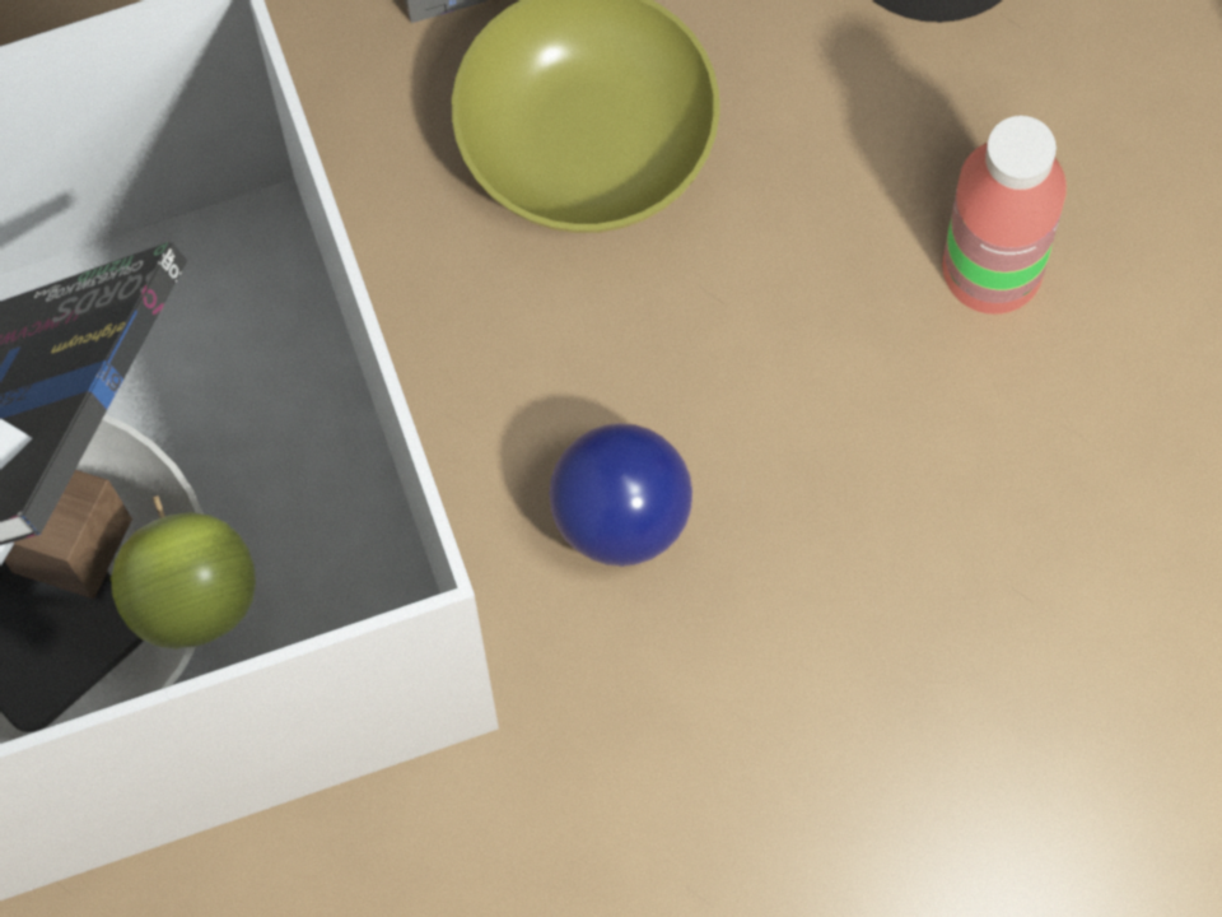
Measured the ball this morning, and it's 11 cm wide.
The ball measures 11 cm across.
